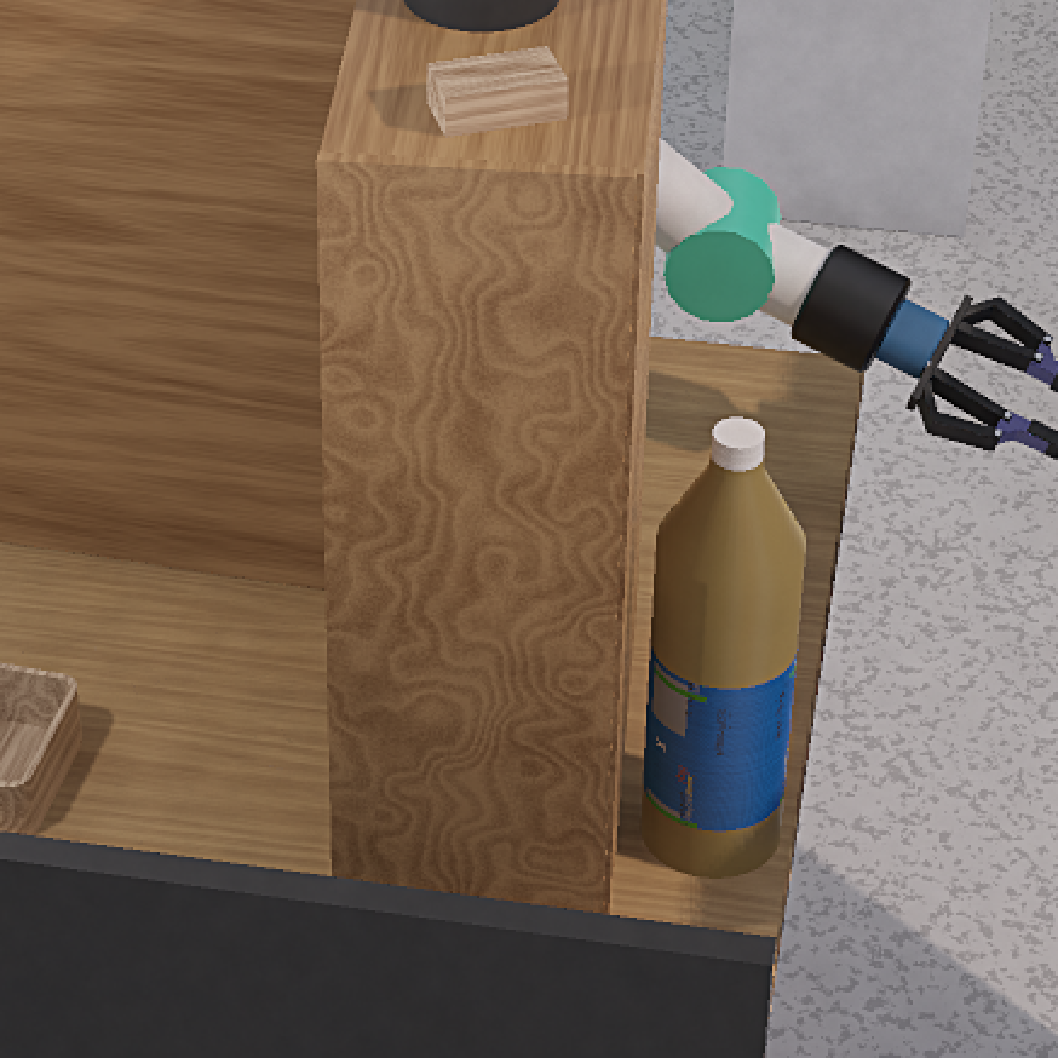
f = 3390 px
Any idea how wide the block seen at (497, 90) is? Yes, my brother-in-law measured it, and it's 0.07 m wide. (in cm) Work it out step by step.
True size ≈ 7.0 cm (given)
No estimate is needed, so the answer is 7.0 cm.
